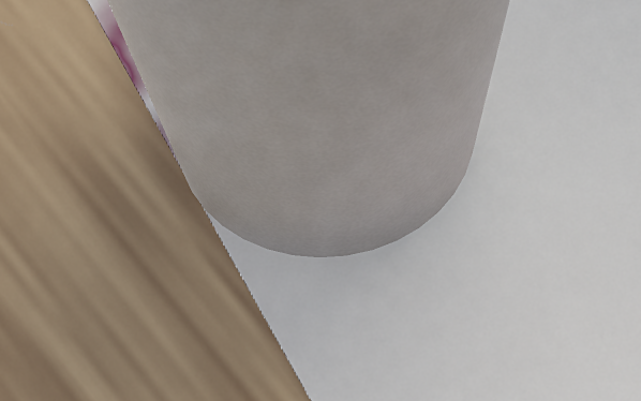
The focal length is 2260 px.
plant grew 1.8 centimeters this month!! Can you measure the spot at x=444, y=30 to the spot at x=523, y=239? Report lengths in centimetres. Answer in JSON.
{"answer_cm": 7.3}
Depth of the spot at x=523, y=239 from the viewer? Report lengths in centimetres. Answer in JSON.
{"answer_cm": 42.1}
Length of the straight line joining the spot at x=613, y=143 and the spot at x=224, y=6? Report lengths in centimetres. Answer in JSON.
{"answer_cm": 11.6}
